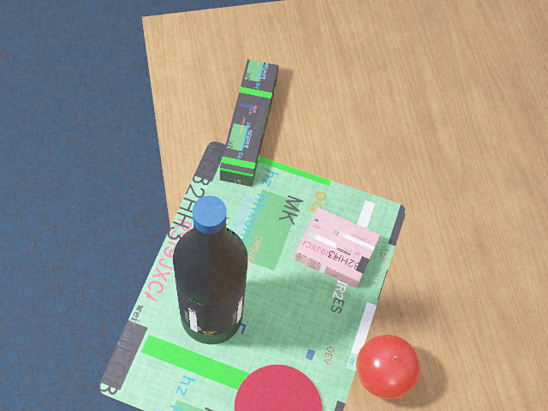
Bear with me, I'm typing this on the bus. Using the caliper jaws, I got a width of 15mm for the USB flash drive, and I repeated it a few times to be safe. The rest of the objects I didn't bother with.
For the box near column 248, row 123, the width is 45mm.
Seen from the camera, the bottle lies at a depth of 765mm.
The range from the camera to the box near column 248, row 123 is 1040mm.
